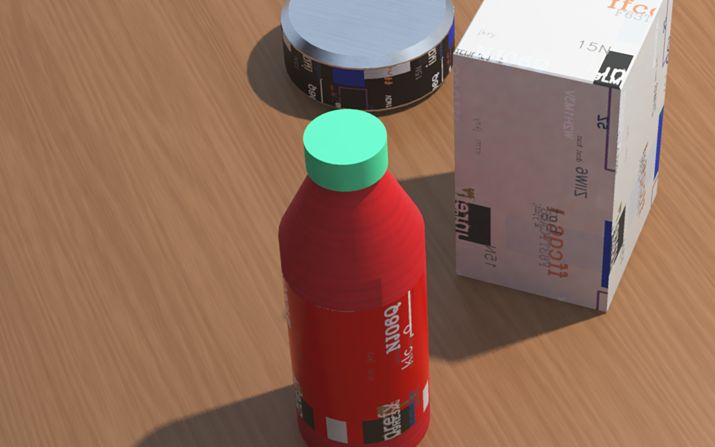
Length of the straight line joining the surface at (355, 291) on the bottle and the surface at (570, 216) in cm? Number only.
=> 13.3
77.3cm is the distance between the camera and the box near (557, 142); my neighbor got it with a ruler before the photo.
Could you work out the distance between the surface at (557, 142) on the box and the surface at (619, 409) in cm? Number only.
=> 11.4
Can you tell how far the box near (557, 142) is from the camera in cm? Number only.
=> 77.3
